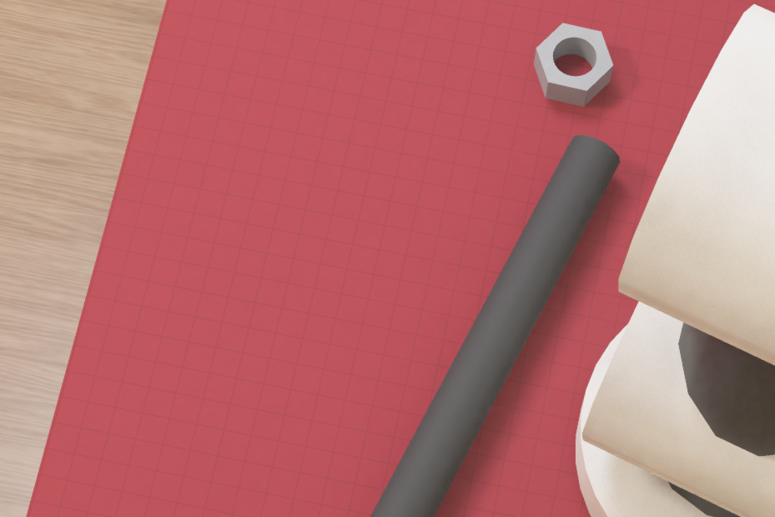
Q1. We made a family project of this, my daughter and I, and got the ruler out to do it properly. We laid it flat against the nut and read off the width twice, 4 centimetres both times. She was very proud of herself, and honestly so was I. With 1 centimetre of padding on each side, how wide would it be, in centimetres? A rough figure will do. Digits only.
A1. 6

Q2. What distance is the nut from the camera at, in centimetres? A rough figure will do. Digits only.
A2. 131

